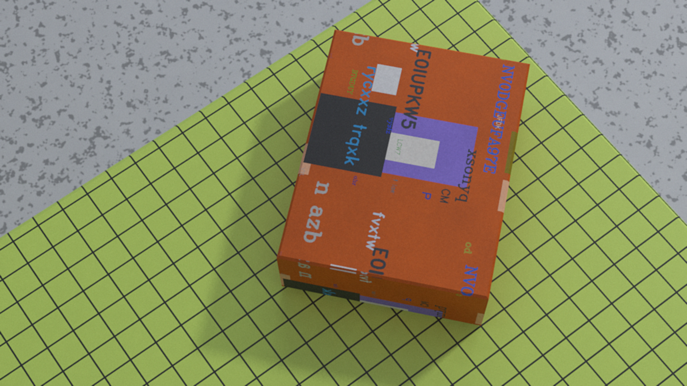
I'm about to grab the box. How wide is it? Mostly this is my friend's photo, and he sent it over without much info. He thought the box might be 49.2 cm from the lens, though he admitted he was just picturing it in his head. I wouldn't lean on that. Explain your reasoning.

Depth ≈ 38.3 cm
Edges: (303, 154), (506, 195)
Span in the image = √((506 − 303)² + (195 − 154)²) = 207 px
Focal length ≈ 1200 px
Physical span = depth × span in the image / focal length = 38.3 × 207 / 1200 = 6.6 cm
